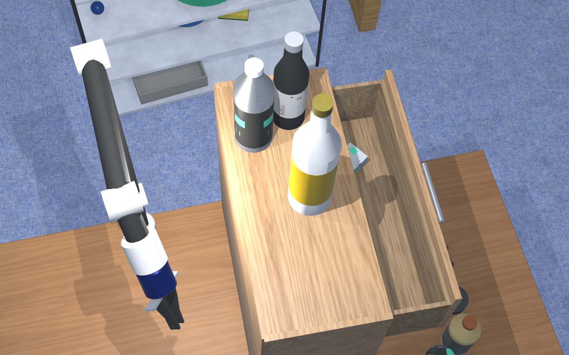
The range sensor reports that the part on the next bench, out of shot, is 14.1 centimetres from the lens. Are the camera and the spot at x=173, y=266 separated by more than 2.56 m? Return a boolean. false
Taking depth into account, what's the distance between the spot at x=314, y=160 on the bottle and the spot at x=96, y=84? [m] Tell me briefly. About 0.42 m.
